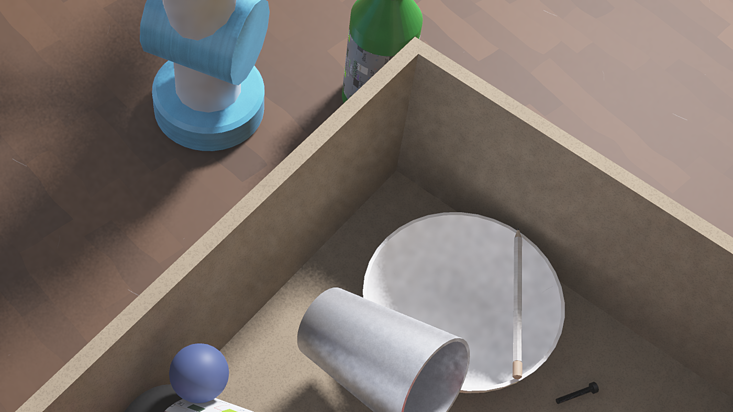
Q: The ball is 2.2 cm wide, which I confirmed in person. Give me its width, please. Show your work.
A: Physical size = 2.2 cm (from the question)
No estimate is needed, so the answer is 2.2 cm.
